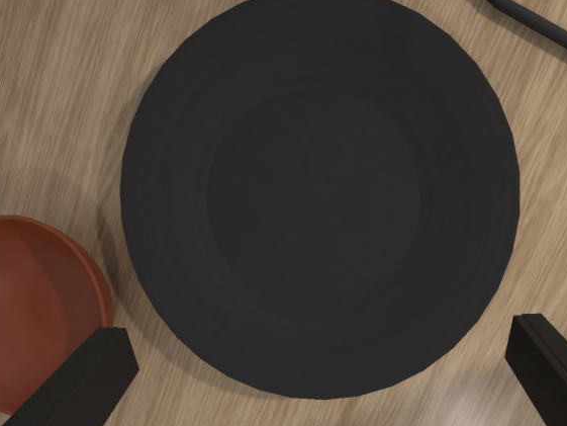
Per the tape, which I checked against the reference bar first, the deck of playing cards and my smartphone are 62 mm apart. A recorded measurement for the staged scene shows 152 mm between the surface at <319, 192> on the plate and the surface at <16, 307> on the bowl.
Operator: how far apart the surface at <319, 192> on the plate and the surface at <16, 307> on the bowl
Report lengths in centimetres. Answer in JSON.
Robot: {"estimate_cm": 15.2}
